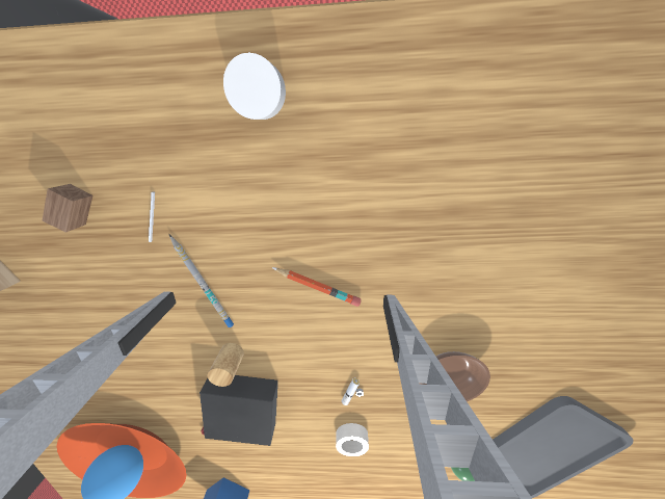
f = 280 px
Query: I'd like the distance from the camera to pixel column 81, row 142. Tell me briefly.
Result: Looks like 260 millimetres.
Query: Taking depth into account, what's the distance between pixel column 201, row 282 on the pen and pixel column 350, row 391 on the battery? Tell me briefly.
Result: They're about 239 millimetres apart.
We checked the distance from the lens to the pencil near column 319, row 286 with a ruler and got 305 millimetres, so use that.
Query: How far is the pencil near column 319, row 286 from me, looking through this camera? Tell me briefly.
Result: It's 305 millimetres.
